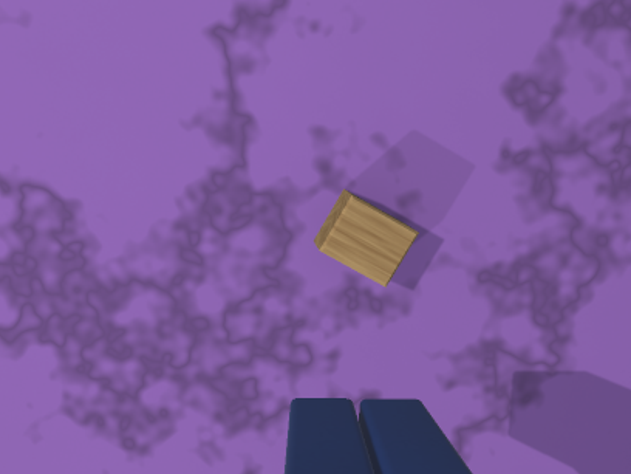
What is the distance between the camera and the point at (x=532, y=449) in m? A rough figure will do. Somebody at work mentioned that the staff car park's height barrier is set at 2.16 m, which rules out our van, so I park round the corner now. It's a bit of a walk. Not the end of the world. 0.21
